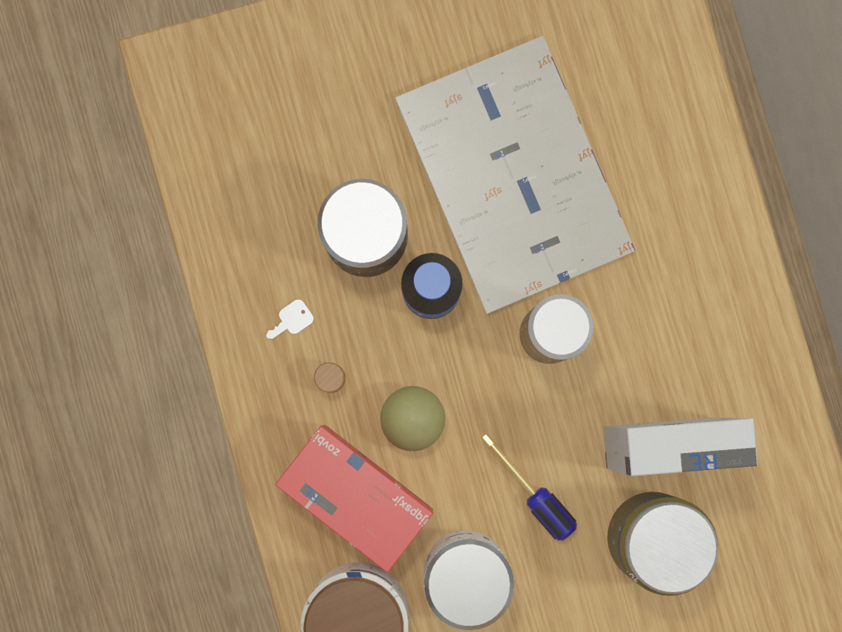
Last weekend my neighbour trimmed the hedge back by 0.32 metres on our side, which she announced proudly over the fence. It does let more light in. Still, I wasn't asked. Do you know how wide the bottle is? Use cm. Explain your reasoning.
Distance ≈ 144.8 cm
Edge pixels: (401, 285), (462, 285)
Size in the image = 462 - 401 = 61 px
Focal length ≈ 1720 px
Actual size = distance * size in the image / focal length = 144.8 * 61 / 1720 = 5.1 cm
